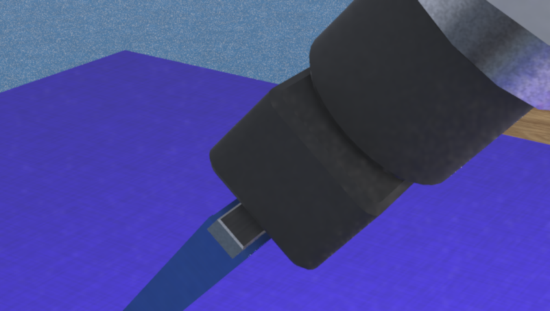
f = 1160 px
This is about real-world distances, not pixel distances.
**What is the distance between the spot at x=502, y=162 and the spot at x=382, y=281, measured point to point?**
Approximately 0.342 m.

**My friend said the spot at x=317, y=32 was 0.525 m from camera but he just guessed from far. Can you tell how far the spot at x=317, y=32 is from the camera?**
Approximately 4.974 m.

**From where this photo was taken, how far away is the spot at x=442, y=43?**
Approximately 0.312 m.

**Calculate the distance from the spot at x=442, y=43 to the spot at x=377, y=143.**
Approximately 0.037 m.

